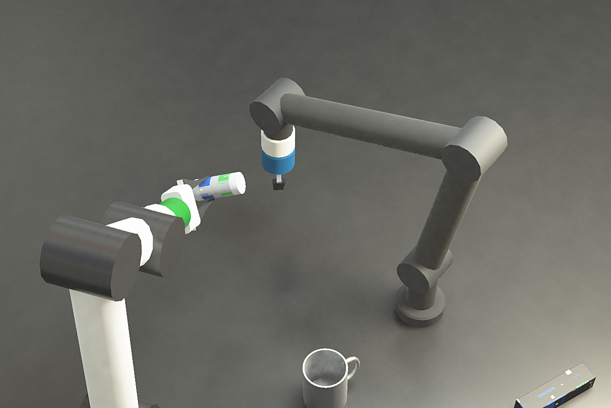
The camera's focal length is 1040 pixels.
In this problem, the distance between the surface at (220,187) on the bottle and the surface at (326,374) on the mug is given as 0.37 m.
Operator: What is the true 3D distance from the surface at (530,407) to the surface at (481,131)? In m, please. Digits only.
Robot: 0.5
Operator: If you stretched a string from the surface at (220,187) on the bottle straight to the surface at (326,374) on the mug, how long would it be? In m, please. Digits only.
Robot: 0.37
